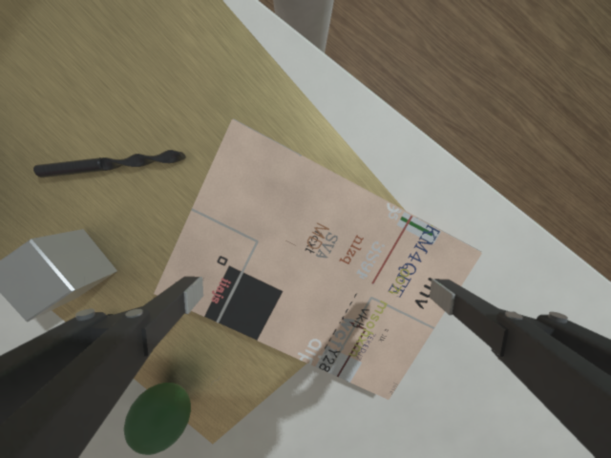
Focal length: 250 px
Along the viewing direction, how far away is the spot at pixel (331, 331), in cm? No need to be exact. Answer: ~17 centimetres.
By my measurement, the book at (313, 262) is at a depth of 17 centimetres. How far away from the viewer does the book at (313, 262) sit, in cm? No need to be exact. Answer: 17 centimetres.
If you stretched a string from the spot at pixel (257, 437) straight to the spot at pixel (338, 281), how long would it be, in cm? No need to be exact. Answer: ~15 centimetres.
